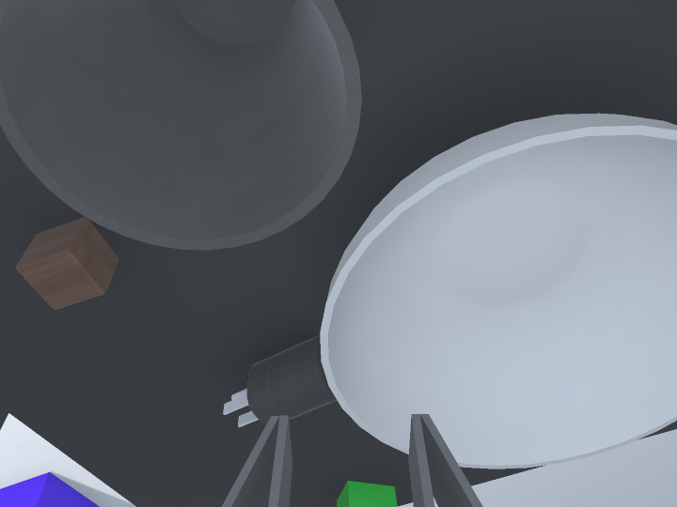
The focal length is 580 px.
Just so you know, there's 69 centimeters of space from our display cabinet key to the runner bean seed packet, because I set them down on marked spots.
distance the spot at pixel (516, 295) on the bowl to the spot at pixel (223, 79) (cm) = 17.7
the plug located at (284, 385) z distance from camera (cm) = 28.5
